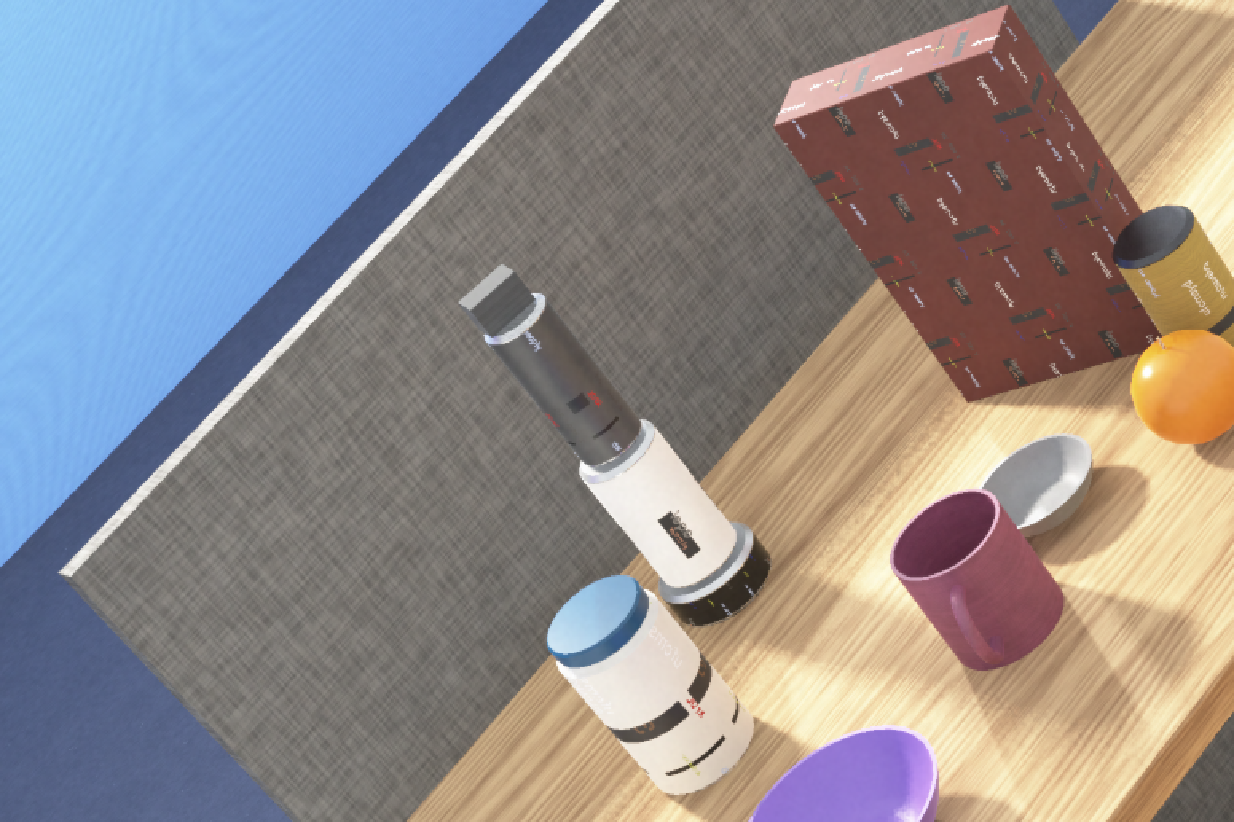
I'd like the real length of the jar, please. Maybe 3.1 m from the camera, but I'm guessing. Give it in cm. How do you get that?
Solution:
Distance ~ 244.3 cm
Endpoints: (575, 594), (724, 777)
Span in the image = sqrt((724 - 575)**2 + (777 - 594)**2) = 236 px
Focal length ~ 3460 px
True span = distance * span in the image / focal length = 244.3 * 236 / 3460 = 16.7 cm
